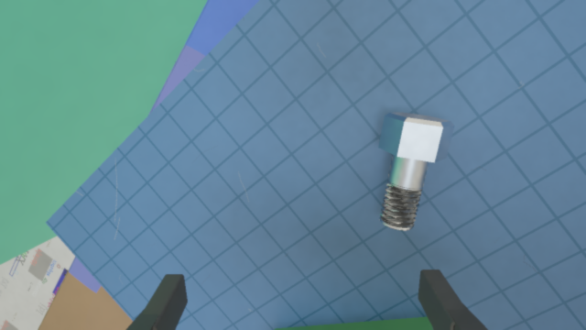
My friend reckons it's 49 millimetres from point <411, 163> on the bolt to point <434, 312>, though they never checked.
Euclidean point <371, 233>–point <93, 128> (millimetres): 739
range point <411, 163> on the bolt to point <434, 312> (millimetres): 58
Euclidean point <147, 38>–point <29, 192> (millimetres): 392
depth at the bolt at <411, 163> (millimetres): 141
